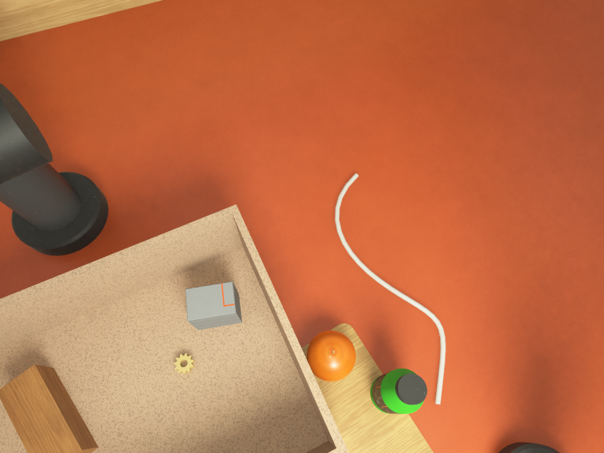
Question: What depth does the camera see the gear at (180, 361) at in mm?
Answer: 542 mm

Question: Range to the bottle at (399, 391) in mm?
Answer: 425 mm

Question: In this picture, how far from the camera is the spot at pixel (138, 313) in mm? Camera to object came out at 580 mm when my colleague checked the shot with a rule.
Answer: 580 mm

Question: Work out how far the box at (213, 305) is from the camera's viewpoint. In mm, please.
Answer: 521 mm

